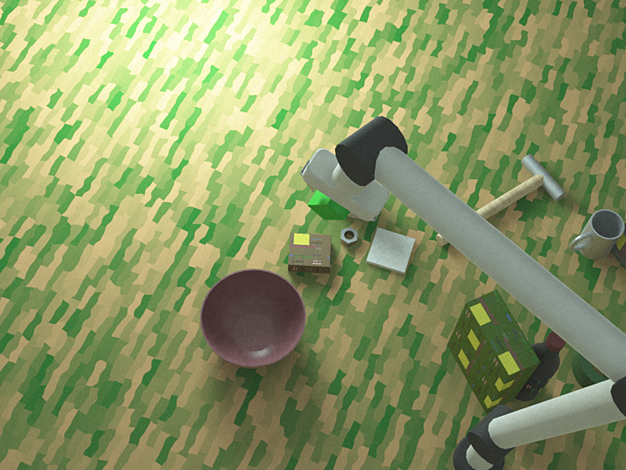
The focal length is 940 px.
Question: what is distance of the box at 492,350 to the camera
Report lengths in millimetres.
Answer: approximately 1554 millimetres

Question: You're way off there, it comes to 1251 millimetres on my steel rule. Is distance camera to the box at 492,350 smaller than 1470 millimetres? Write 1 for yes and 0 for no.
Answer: 1

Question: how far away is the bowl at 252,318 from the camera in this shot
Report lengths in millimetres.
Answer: approximately 1420 millimetres

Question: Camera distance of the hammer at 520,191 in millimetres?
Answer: approximately 1524 millimetres

